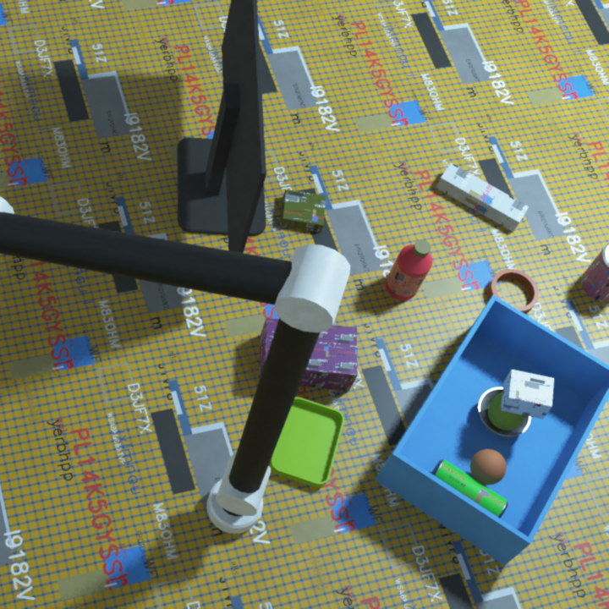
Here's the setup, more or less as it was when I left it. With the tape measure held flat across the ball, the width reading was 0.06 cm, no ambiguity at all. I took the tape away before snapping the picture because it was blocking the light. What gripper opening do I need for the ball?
I think there's been a mix-up: it looks like 0.06 metres, not 0.06 cm.
